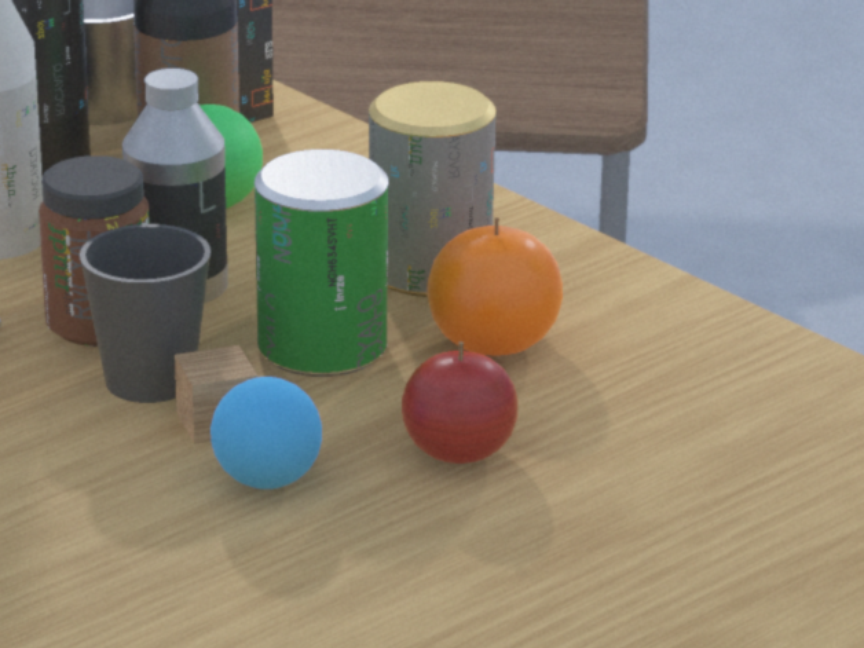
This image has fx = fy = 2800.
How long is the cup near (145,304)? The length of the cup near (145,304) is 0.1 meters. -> 0.1 meters
